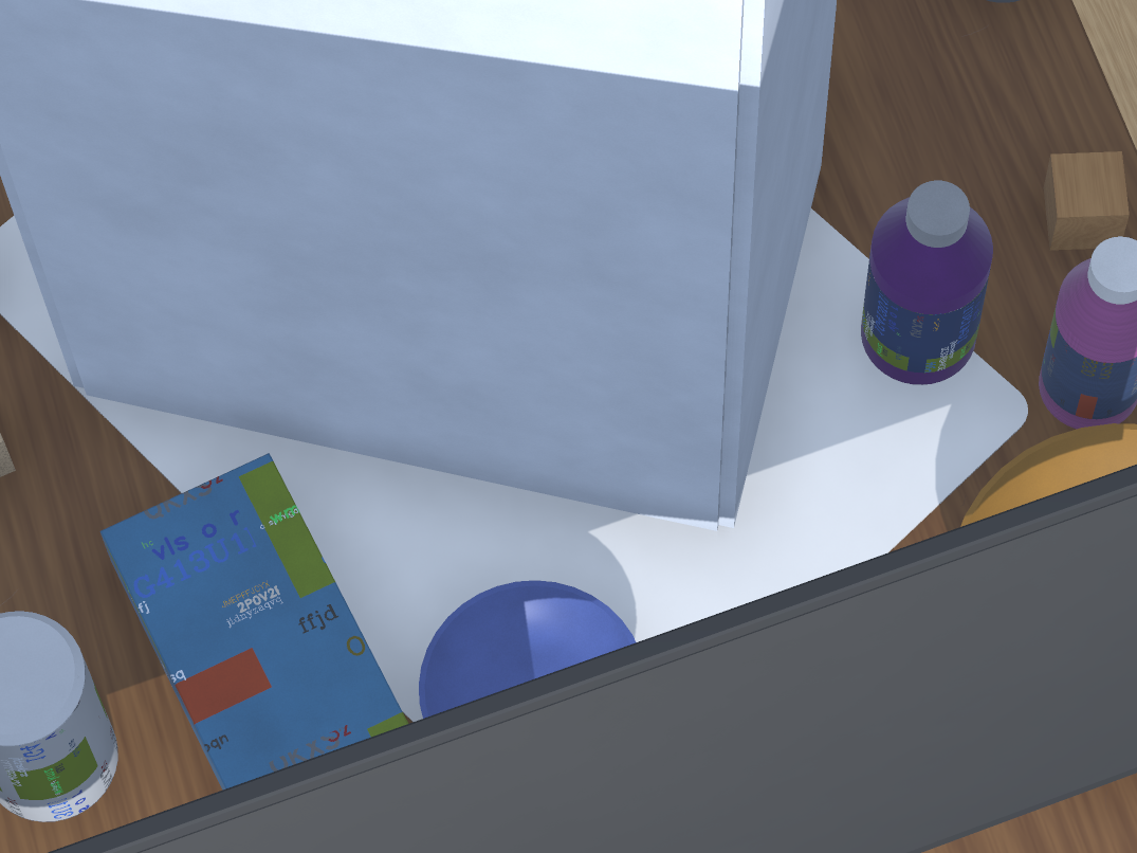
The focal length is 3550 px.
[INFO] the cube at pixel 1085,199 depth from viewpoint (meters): 1.84
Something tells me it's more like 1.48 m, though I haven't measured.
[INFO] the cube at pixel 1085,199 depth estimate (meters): 1.84
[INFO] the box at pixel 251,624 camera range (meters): 1.73
